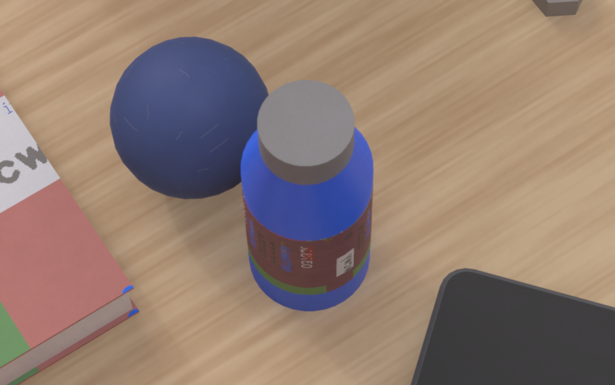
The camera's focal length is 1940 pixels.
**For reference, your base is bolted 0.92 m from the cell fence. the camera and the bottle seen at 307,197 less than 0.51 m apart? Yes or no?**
no

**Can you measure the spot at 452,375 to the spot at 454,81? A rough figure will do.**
about 0.12 m

